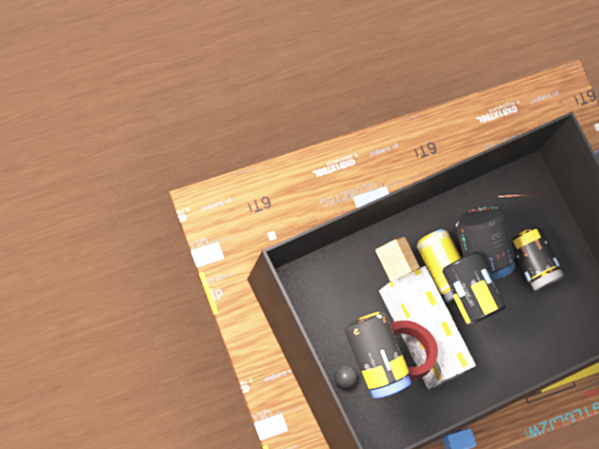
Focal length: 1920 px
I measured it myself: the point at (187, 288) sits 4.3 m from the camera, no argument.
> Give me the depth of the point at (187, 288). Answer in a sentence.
The point at (187, 288) is at a depth of 4.3 m.
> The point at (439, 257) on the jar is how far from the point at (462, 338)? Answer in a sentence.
The straight-line distance between the point at (439, 257) on the jar and the point at (462, 338) is 0.15 m.
